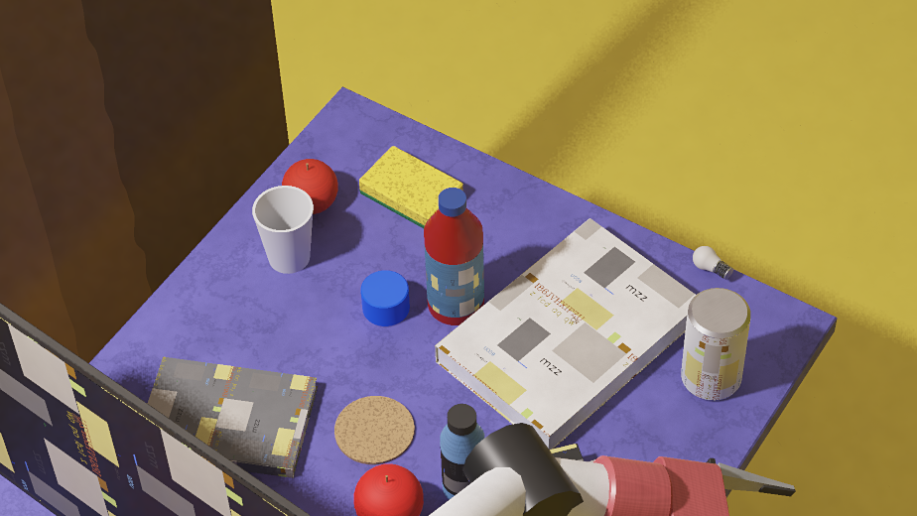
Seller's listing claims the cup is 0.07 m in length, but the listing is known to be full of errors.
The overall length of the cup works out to 0.1 m.
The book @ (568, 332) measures 0.18 m across.
